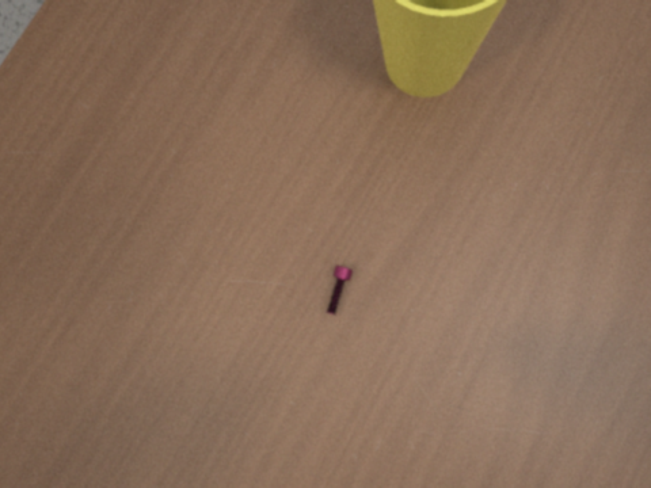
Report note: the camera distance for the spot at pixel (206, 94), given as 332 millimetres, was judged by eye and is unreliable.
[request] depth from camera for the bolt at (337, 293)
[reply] 311 millimetres
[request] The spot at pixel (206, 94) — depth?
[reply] 353 millimetres
